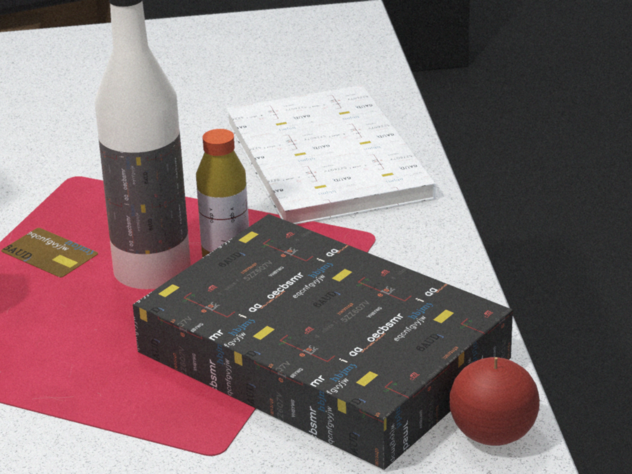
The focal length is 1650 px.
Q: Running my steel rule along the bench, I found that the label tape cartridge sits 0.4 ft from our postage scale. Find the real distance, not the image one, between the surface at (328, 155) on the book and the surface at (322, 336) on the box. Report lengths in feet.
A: 1.2 ft
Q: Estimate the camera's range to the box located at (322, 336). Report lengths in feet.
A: 4.7 ft
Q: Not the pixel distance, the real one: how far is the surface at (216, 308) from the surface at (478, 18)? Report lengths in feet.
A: 7.6 ft
